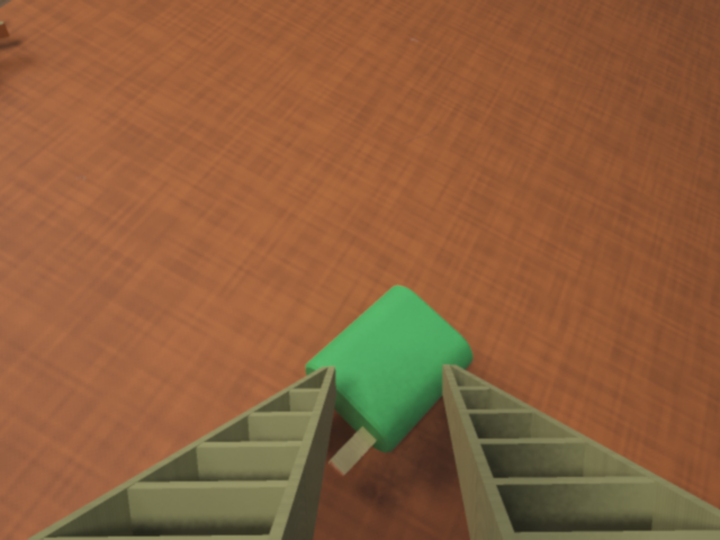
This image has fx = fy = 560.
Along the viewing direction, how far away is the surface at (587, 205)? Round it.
approx. 26 centimeters
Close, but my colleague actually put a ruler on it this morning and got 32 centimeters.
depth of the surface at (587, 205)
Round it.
32 centimeters
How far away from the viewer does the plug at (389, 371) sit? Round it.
approx. 22 centimeters
